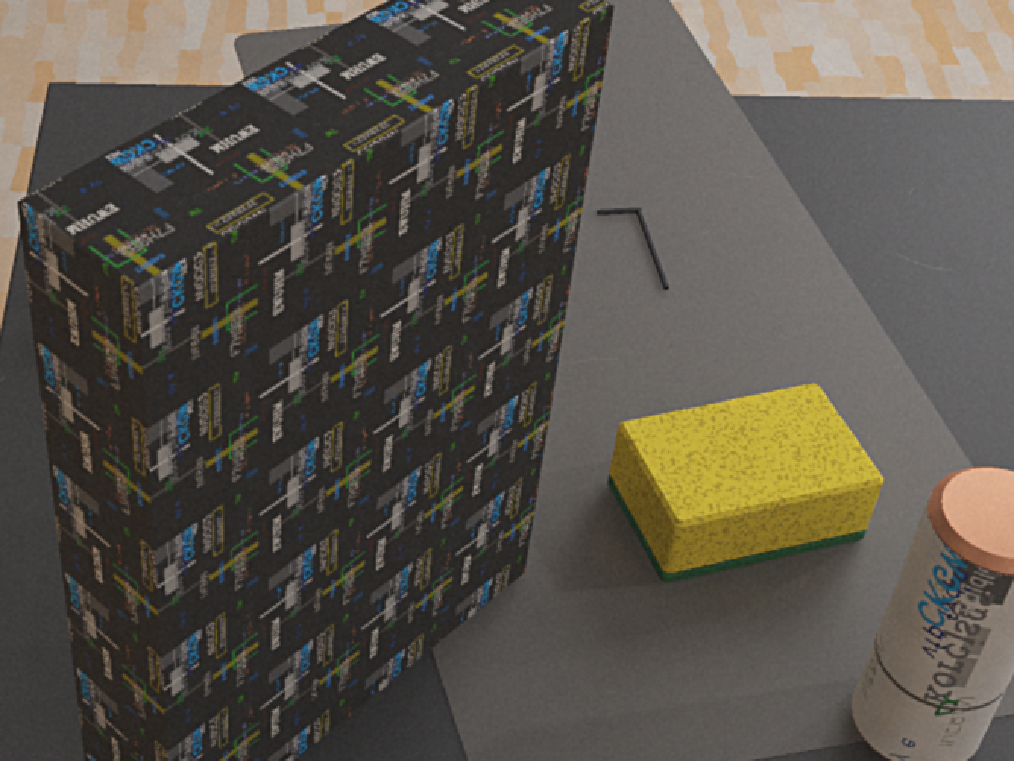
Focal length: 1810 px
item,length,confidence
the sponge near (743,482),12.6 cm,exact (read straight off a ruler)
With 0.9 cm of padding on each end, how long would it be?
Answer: That comes to 14.4 cm.
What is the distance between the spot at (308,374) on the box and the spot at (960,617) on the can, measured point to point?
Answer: 30.8 cm
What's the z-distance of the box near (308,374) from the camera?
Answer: Depth: 67.1 cm.
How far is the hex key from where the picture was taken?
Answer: It's 111.6 cm away.
